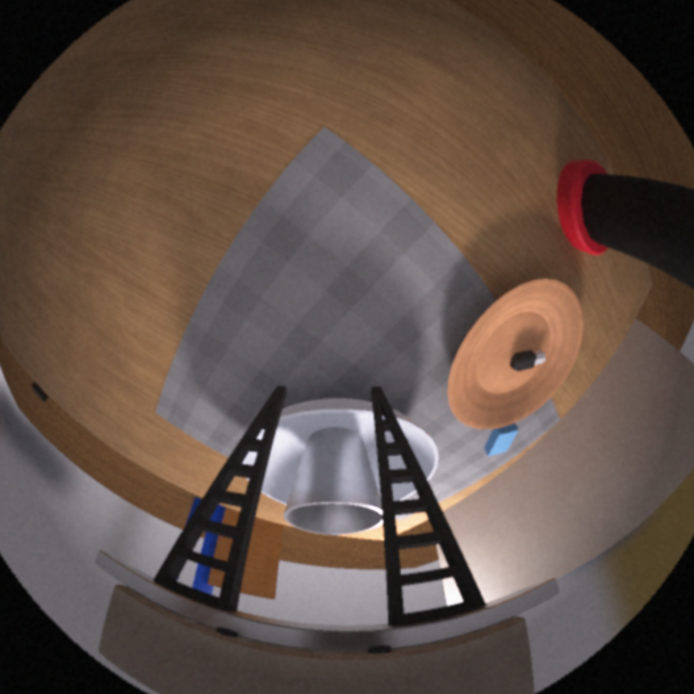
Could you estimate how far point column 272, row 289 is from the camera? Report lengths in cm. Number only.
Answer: 17.4
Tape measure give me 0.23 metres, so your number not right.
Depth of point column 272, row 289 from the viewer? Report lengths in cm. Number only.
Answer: 23
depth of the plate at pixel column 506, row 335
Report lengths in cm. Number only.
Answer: 25.7
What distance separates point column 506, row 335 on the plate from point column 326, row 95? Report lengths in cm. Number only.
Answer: 31.6
